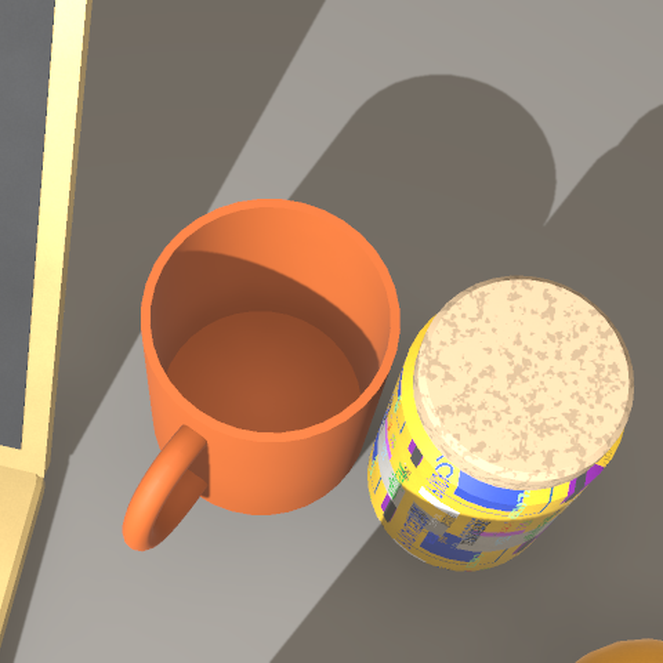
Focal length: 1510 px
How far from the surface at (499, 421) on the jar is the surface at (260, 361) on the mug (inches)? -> ~6in
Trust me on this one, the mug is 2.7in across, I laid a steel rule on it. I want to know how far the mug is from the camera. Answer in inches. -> ~21in
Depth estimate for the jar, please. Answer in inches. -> ~15.9in
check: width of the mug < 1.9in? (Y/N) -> N
